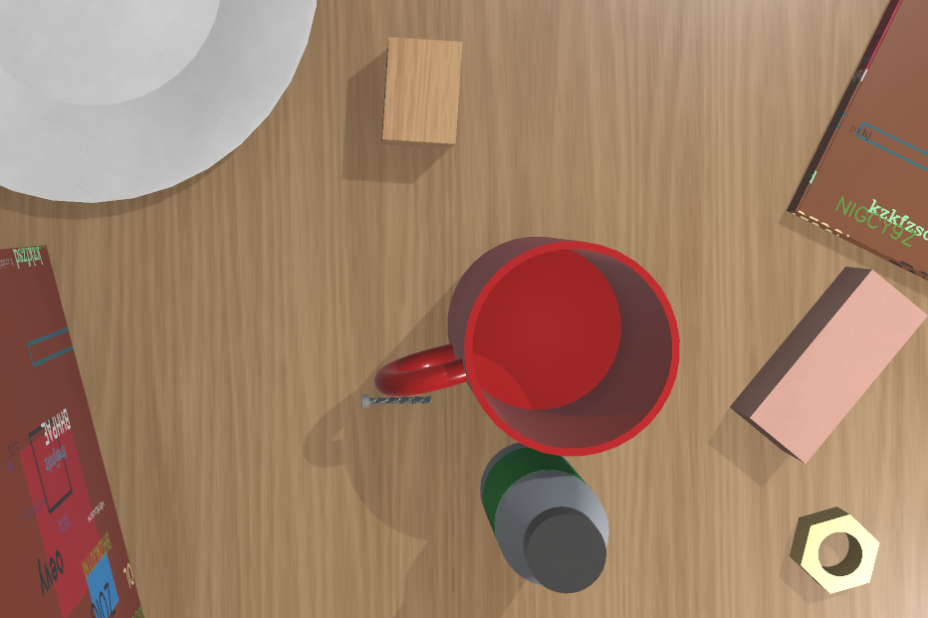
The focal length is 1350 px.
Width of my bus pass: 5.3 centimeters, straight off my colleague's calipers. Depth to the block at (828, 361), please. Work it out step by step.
True span ≈ 4.0 cm
Opposite edges: (793, 331), (865, 391)
Span in pixels = √((865 - 793)² + (391 - 331)²) = 94 px
Distance = focal length · true span / span in pixels = 1350 · 4.0 / 94 = 57.4 cm
